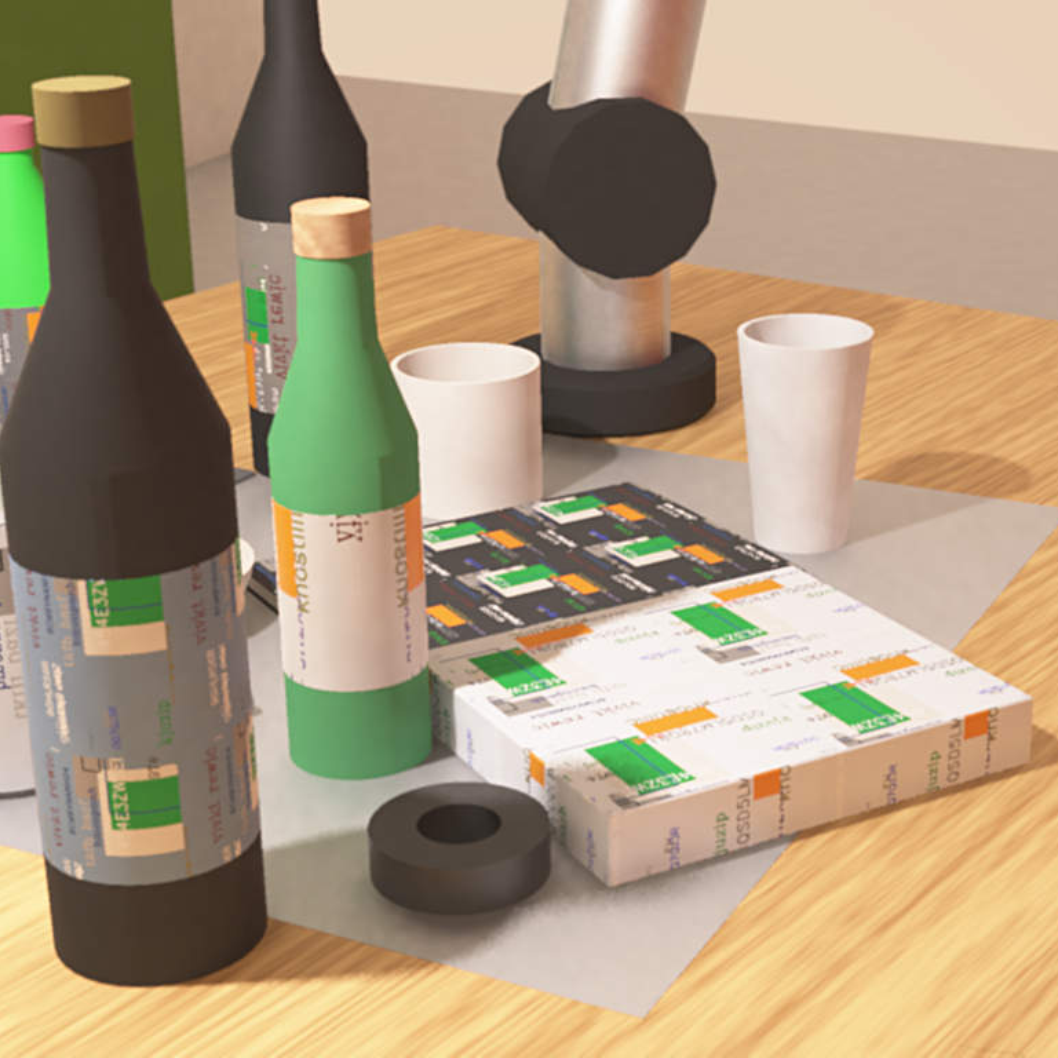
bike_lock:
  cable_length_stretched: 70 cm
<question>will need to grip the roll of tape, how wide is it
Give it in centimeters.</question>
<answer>6.7</answer>
